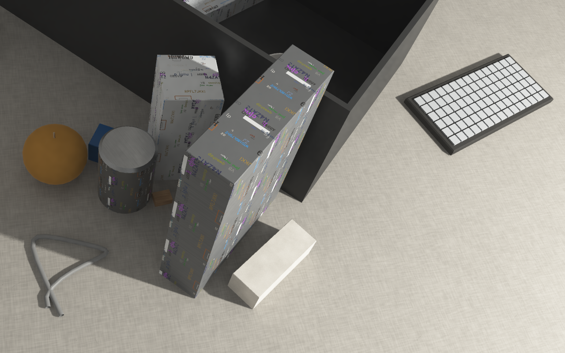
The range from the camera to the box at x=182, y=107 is 774 mm.
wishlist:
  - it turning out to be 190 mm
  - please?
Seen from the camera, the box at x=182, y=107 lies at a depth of 774 mm.
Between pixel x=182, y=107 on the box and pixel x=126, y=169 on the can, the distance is 103 mm.
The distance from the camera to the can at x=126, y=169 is 772 mm.
